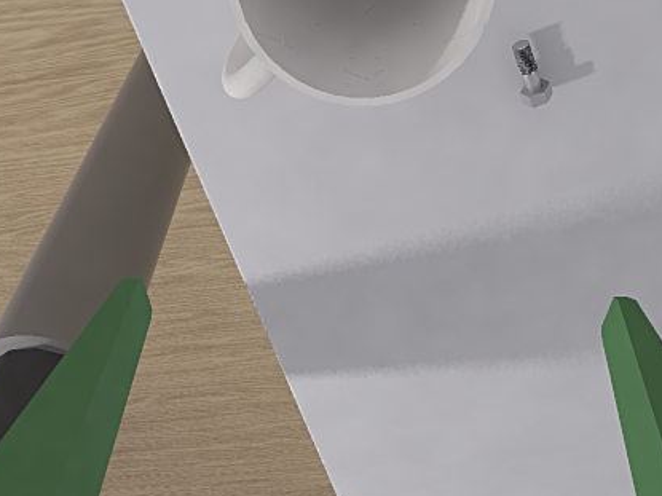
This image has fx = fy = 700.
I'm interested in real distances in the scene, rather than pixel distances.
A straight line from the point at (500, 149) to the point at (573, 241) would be 3.2 inches long.
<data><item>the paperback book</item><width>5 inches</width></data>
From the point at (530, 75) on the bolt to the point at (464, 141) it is 2 inches.
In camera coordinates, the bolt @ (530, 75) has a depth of 12.4 inches.
